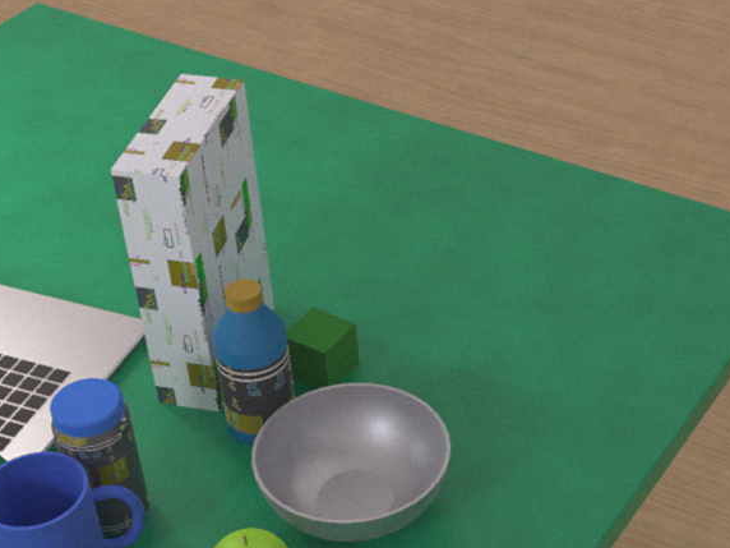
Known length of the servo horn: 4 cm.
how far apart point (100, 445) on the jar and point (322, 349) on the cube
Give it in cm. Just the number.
24.5

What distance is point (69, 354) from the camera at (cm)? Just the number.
140.1

